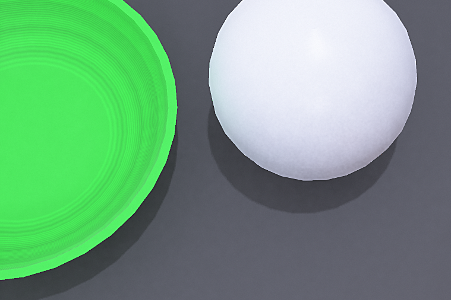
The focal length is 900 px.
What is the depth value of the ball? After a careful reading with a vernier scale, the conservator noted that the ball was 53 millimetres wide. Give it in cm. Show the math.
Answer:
True span ≈ 5.3 cm (from the question)
Opposite edges: (239, 149), (385, 3)
Span in pixels = √((385 − 239)² + (149 − 3)²) = 206 px
Depth = focal length × true span ÷ span in pixels = 900 × 5.3 ÷ 206 = 23.2 cm
